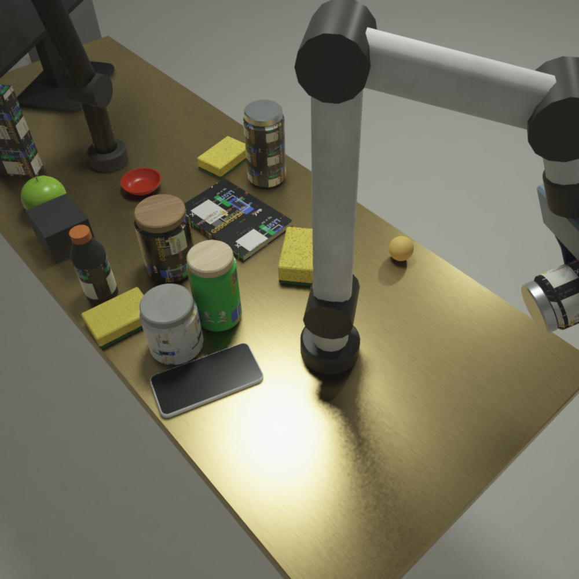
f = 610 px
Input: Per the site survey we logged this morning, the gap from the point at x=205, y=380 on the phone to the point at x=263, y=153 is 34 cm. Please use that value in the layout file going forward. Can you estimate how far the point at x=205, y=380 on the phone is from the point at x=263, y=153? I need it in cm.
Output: I get 34 cm.
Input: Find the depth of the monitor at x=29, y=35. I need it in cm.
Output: Depth: 95.5 cm.
